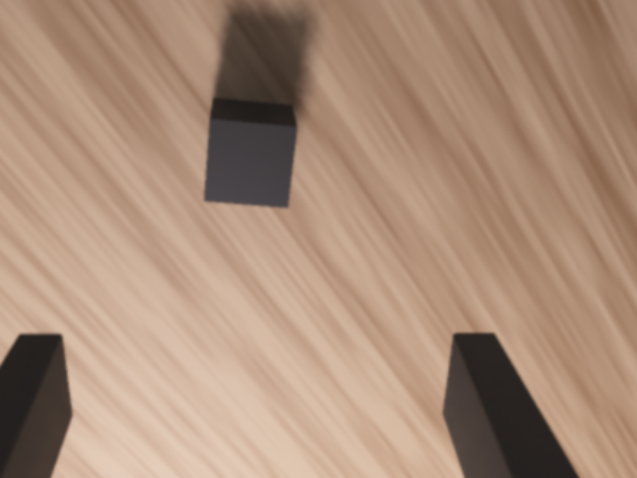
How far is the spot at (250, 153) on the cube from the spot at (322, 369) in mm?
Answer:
104mm.
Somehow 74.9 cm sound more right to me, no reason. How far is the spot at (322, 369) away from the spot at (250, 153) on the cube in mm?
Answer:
104mm.
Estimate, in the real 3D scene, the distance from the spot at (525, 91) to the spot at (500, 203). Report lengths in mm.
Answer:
41mm.
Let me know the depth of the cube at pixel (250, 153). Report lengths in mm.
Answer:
224mm.
